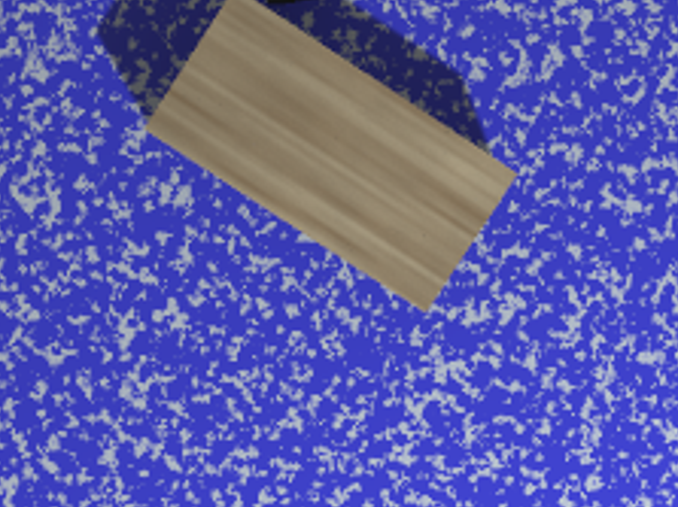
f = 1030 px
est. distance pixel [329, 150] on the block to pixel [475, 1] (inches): 3
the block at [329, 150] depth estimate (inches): 14
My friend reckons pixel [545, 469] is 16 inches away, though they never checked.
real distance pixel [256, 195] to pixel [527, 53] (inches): 4
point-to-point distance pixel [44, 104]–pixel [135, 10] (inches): 2
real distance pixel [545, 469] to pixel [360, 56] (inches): 6
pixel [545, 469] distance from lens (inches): 15
